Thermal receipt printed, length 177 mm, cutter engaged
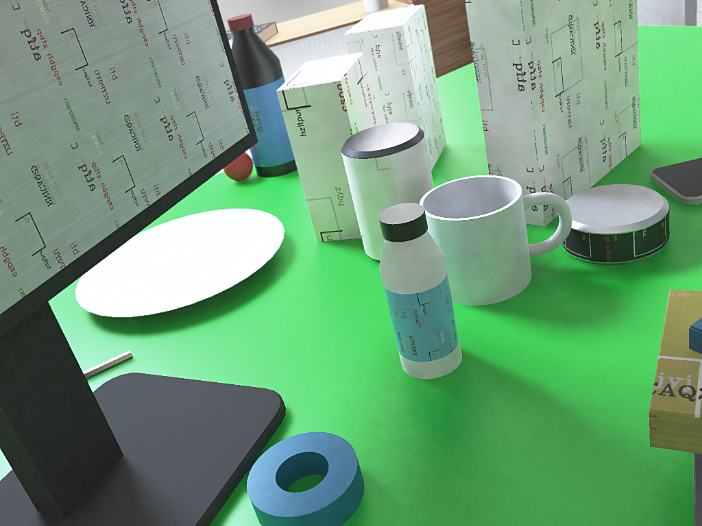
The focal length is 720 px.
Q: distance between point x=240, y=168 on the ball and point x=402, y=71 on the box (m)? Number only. 0.259
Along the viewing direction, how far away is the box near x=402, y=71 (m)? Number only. 0.766
